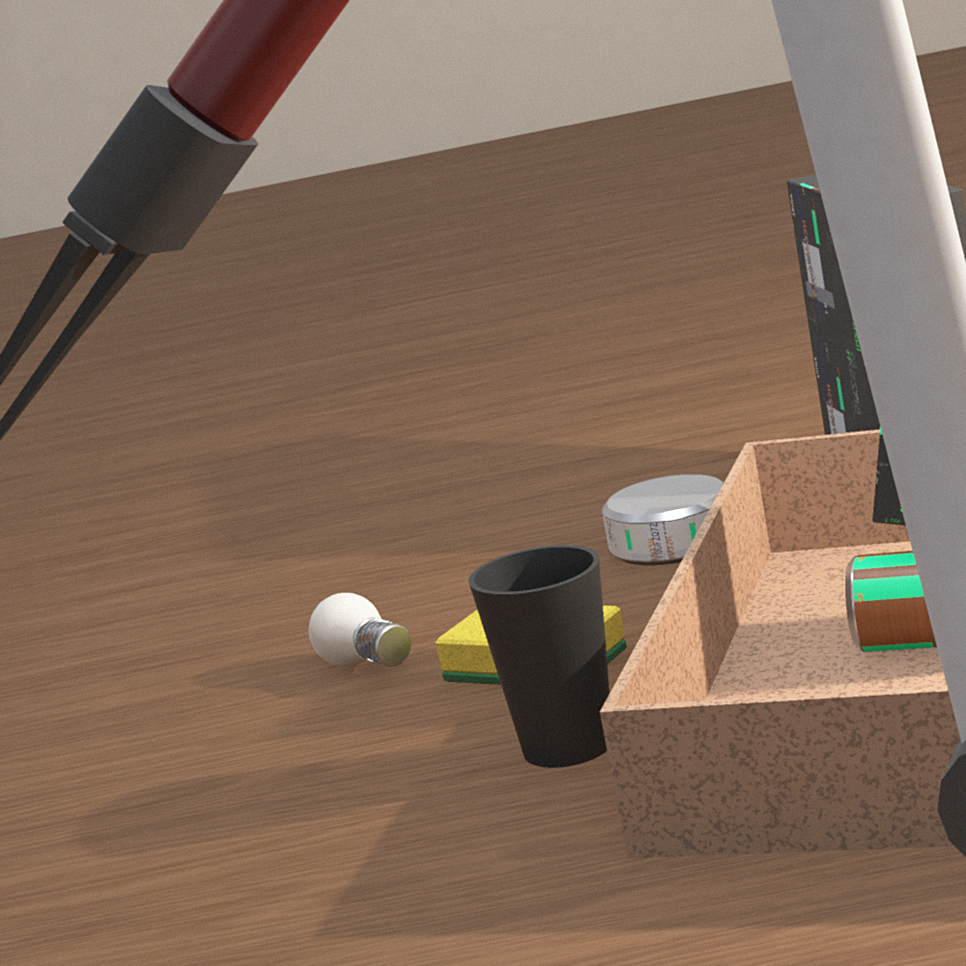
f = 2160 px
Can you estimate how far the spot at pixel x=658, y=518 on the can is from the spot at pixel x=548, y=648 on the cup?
0.3 m.
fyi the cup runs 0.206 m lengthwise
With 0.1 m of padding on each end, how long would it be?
0.406 m.
